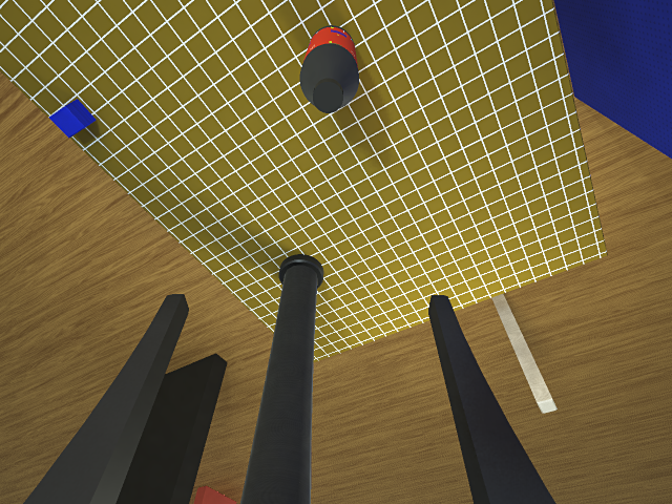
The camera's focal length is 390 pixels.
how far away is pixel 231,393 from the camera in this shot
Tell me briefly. About 224 cm.
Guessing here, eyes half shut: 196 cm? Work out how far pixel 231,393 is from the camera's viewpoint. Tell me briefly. 224 cm, roughly.
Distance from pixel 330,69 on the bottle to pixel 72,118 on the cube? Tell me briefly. Close to 42 cm.
